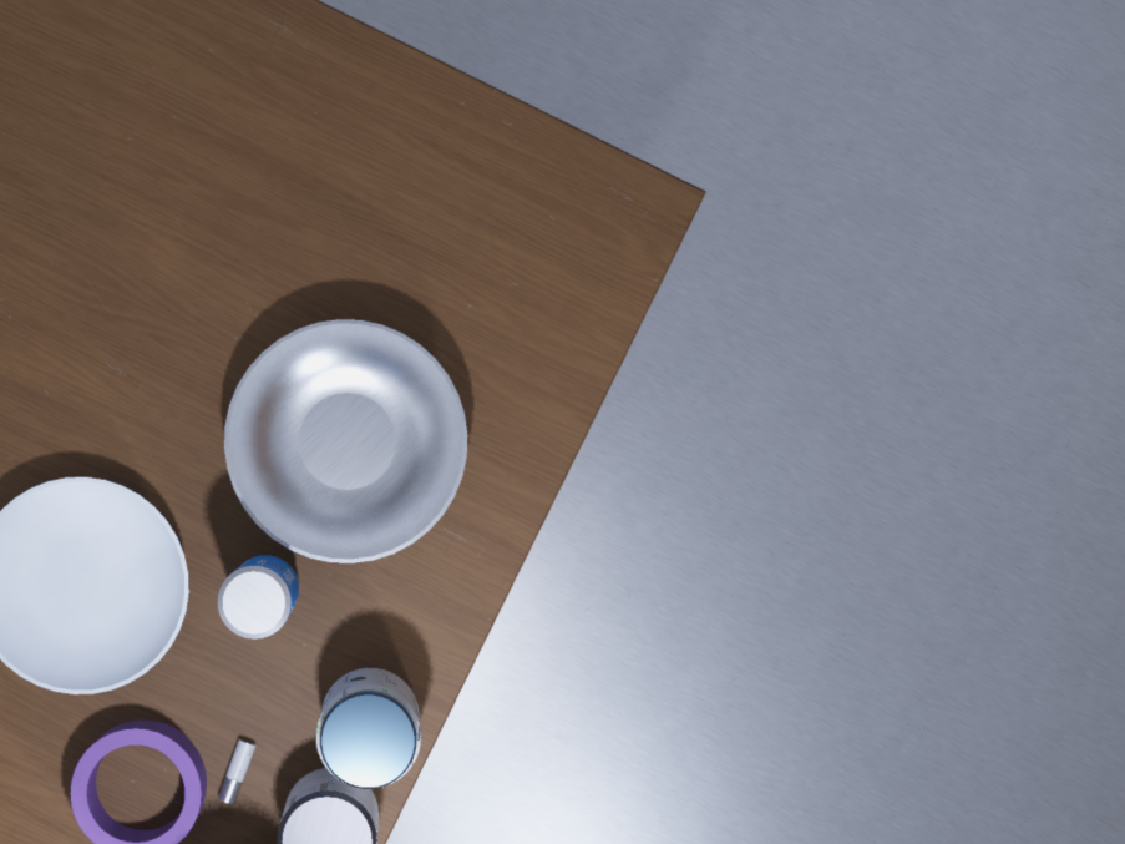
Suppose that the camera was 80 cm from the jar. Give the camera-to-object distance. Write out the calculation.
Depth = 80.0 cm (as stated)
There's nothing to calculate: the depth is 80.0 cm.
